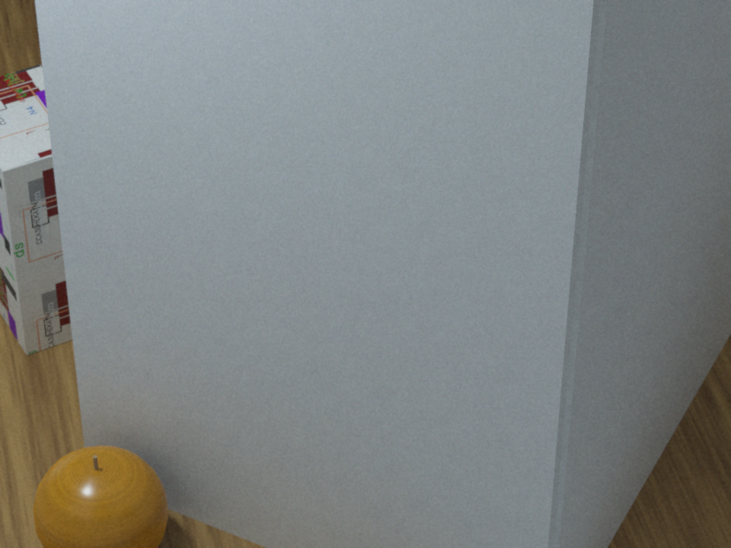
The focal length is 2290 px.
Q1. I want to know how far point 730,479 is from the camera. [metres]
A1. Roughly 1.43 meters from the viewpoint.

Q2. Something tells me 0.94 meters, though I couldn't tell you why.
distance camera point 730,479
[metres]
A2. I'd estimate 1.43 meters.

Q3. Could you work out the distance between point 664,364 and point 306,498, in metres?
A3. ~0.23 meters

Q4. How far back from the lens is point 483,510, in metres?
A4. Maybe 1.27 meters.

